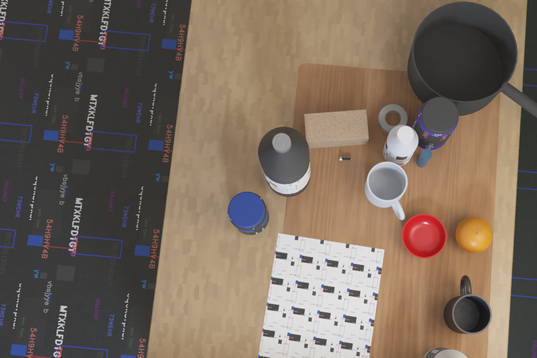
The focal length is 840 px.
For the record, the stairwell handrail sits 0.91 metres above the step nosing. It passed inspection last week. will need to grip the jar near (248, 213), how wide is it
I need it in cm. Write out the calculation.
Depth ≈ 154.8 cm
Opposite edges: (231, 222), (265, 204)
Apparent span = sqrt((265 - 231)^2 + (222 - 204)^2) = 38 px
Physical span = depth * apparent span / focal length = 154.8 * 38 / 840 = 7.0 cm
